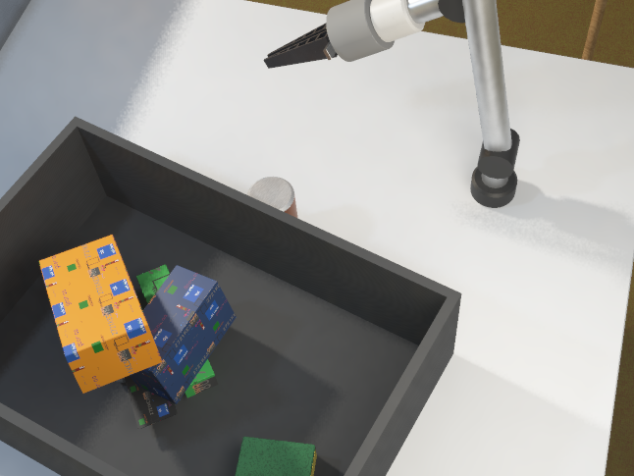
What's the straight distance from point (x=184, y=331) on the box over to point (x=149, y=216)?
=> approximately 0.3 m
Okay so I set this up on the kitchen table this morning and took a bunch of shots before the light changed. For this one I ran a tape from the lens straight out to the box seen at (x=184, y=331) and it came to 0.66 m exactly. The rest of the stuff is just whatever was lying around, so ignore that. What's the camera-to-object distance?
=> 0.66 m
